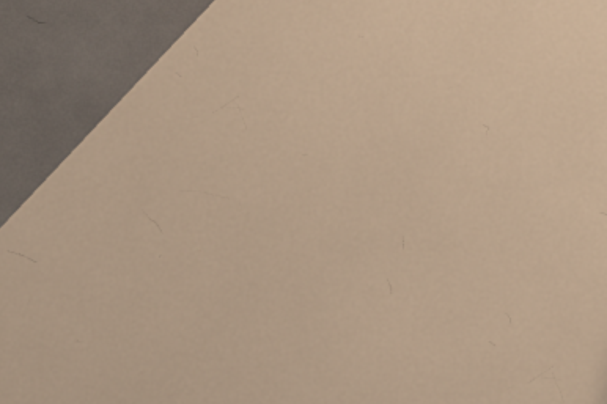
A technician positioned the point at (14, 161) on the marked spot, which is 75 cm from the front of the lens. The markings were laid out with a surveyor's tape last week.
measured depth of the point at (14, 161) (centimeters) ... 75
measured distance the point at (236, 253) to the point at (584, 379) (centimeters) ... 5
